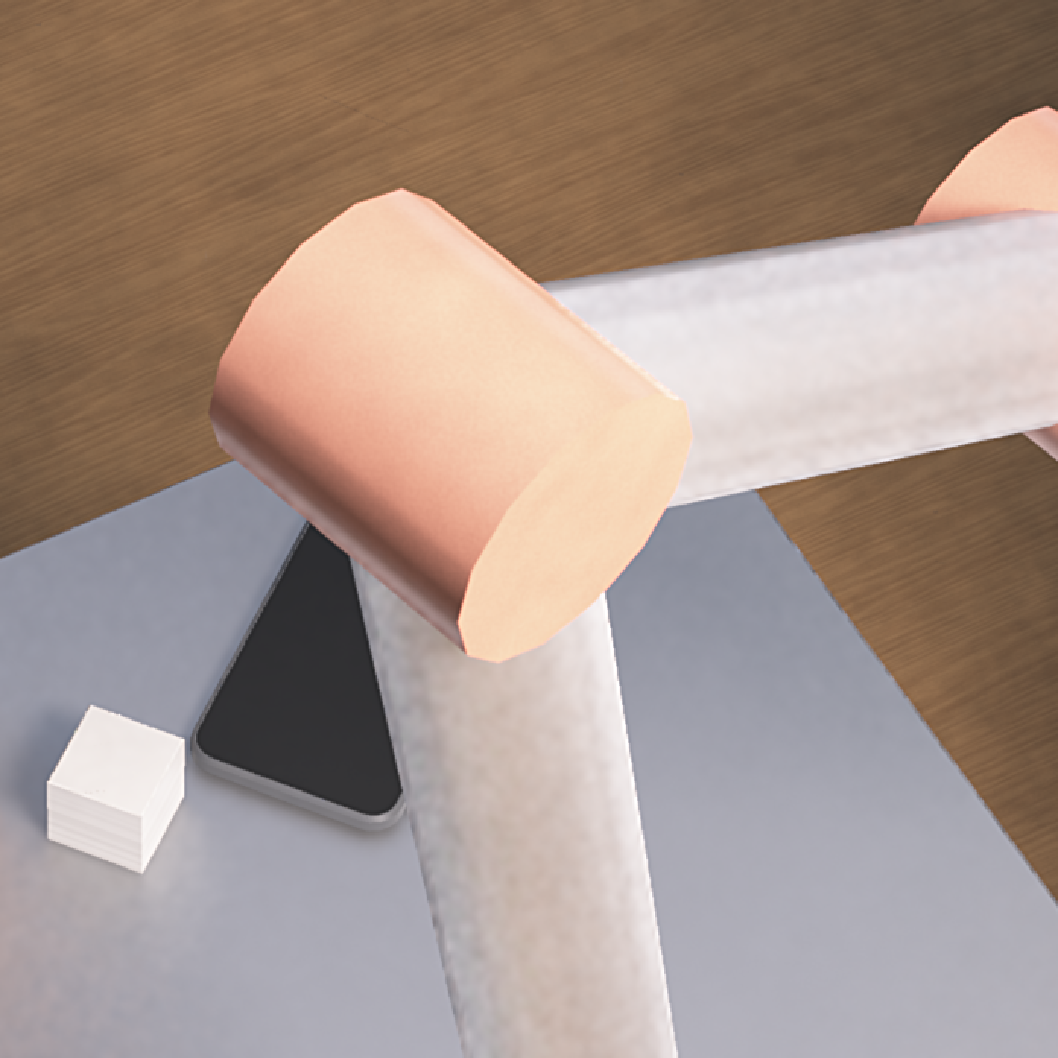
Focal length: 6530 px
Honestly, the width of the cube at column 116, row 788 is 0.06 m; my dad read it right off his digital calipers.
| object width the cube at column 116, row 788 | 0.06 m |
